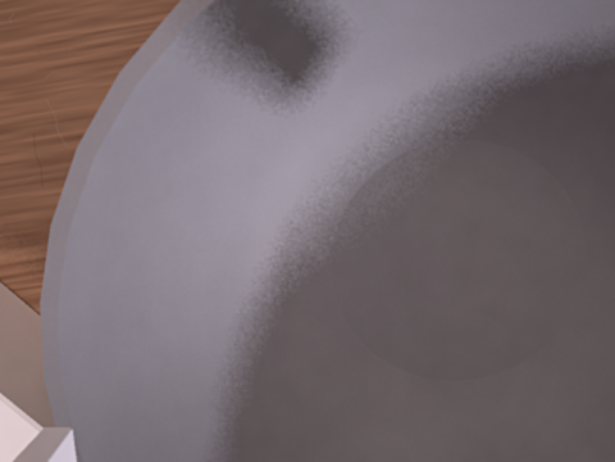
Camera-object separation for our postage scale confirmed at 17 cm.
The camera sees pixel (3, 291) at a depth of 18.3 cm.
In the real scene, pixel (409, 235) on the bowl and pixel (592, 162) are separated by 4.7 cm, point to point.
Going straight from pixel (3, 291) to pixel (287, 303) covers 7.4 cm.
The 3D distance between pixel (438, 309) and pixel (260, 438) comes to 5.4 cm.
